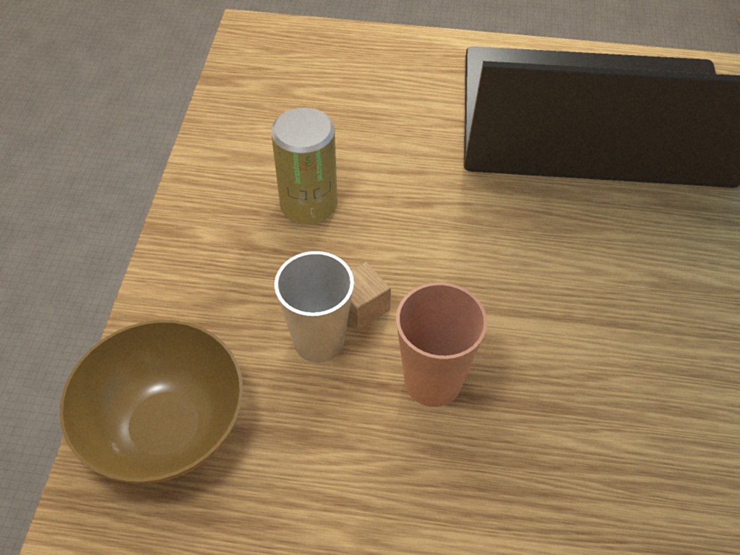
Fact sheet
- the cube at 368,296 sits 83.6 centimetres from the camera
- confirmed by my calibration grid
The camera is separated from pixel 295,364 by 83.8 centimetres.
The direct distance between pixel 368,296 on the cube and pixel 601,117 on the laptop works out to 30.5 centimetres.
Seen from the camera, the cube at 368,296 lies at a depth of 83.6 centimetres.
